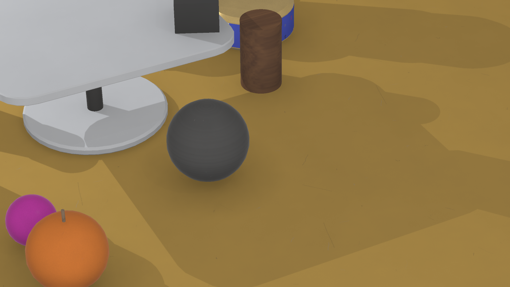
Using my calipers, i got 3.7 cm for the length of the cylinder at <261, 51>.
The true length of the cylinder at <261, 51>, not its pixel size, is 3.7 cm.
